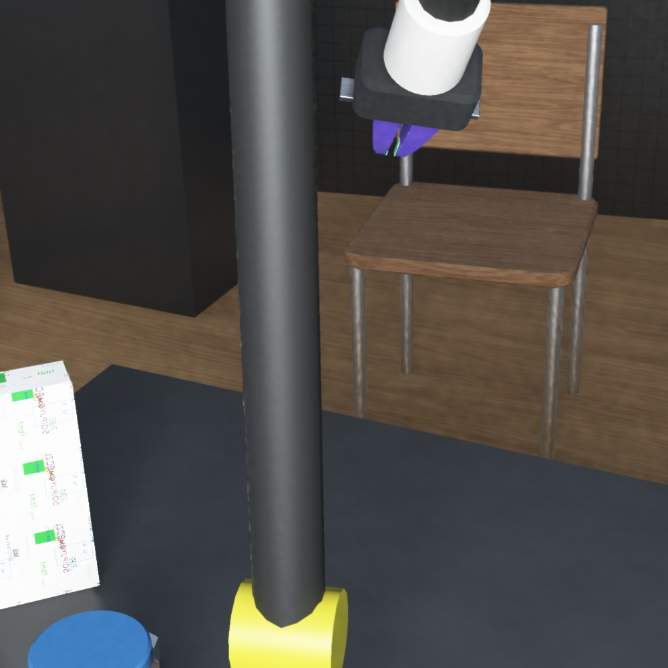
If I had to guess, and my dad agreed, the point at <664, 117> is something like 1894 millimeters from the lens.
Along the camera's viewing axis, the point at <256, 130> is 605 millimeters out.
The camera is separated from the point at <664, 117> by 3642 millimeters.
